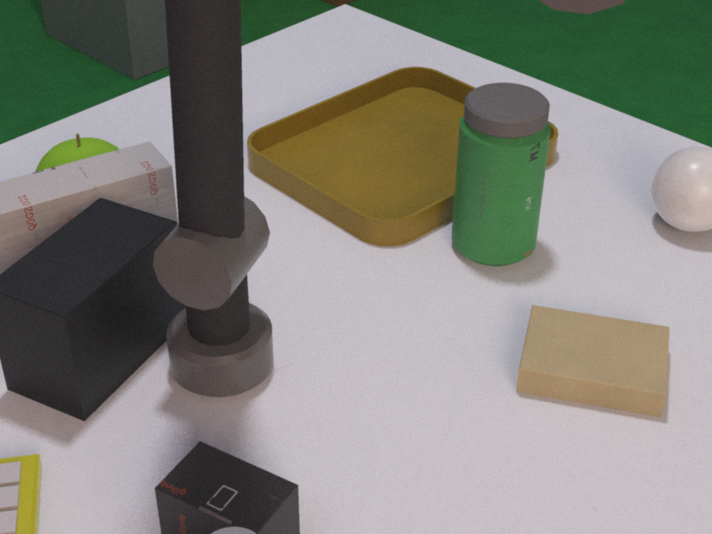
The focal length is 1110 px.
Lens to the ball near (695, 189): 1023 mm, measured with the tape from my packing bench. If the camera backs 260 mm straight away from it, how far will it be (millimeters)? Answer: 1283 mm.
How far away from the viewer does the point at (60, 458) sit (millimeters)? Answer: 827 mm.
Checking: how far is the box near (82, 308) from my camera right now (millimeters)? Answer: 813 mm.
